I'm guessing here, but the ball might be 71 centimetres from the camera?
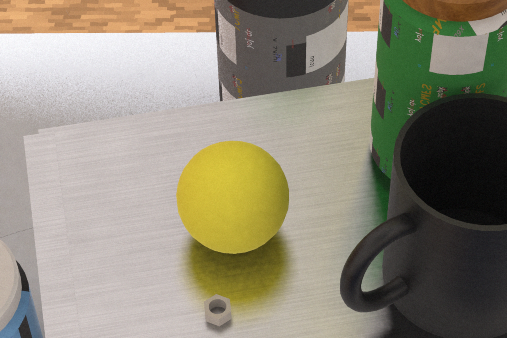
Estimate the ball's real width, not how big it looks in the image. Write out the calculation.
Distance from the camera ≈ 66.3 cm
Edges: (176, 197), (288, 197)
Size in pixels = 288 − 176 = 112 px
Focal length ≈ 1340 px
Actual size = distance from the camera × size in pixels / focal length = 66.3 × 112 / 1340 = 5.5 cm
